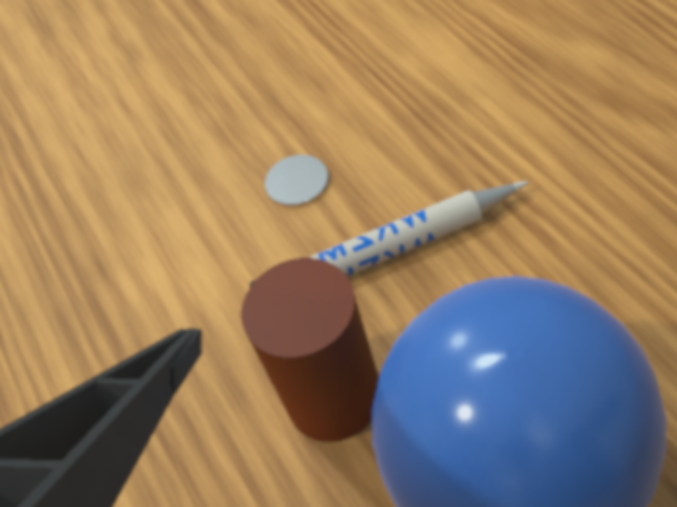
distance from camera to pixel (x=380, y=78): 32 cm
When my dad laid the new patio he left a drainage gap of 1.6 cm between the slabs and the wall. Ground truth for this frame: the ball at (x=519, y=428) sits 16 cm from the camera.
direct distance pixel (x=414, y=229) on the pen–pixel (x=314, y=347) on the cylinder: 7 cm
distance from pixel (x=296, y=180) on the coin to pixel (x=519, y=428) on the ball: 15 cm
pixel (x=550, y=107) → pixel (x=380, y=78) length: 6 cm
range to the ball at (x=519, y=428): 16 cm
